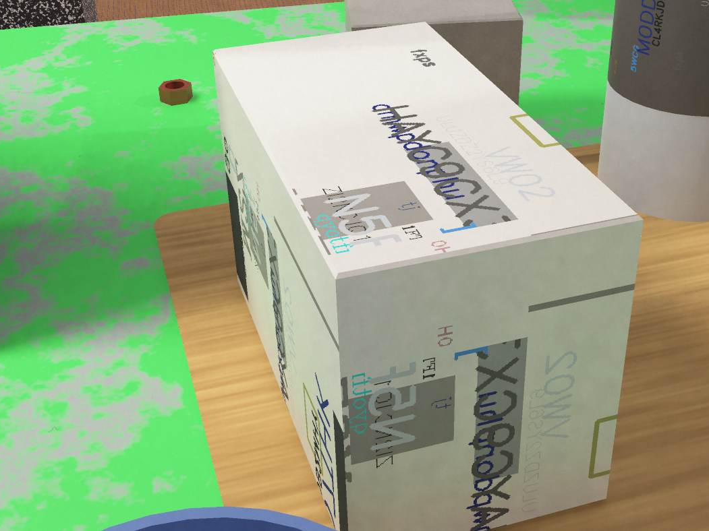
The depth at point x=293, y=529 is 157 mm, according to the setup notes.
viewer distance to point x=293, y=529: 157 mm
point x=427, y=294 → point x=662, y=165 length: 141 mm
